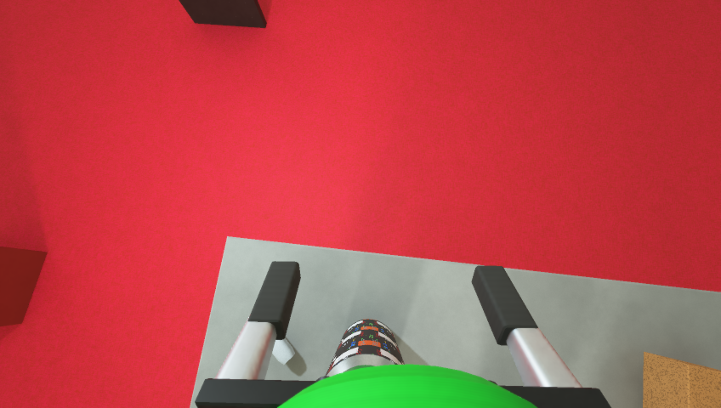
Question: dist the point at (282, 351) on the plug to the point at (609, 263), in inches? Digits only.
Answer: 53.4

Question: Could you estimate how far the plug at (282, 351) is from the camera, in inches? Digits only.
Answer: 10.5

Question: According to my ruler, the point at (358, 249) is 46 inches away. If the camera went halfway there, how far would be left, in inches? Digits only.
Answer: 23

